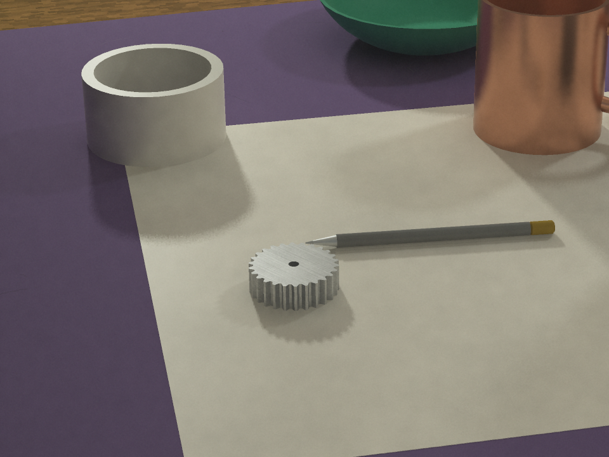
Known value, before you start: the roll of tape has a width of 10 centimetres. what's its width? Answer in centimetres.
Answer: 10 centimetres wide.
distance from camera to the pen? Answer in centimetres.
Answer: 101.4 centimetres from the camera.
